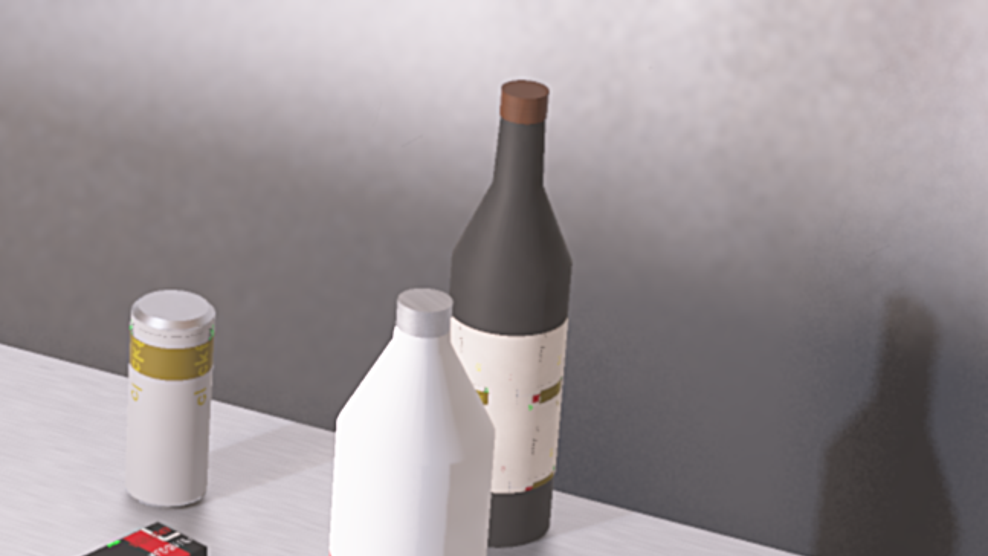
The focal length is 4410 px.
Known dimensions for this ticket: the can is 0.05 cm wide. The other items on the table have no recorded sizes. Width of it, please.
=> Roughly 0.05 m. The 0.05 cm figure must have the wrong number or unit.
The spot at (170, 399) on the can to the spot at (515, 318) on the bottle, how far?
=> 0.23 m
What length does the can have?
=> 0.14 m
